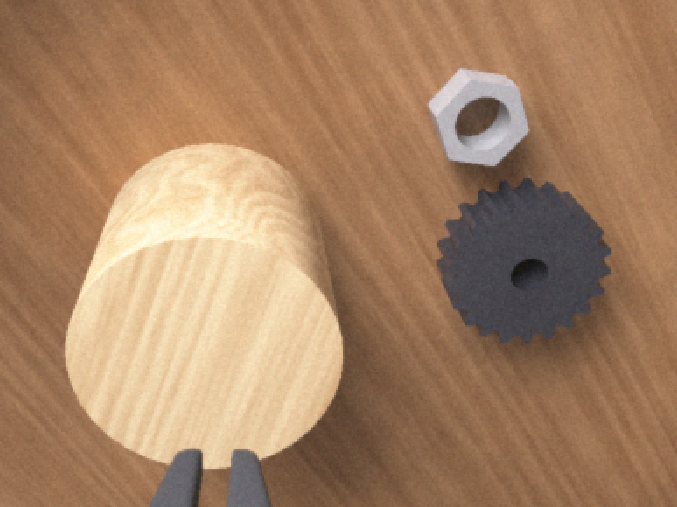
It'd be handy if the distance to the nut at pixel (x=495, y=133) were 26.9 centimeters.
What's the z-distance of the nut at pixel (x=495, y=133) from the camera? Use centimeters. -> ~20 centimeters
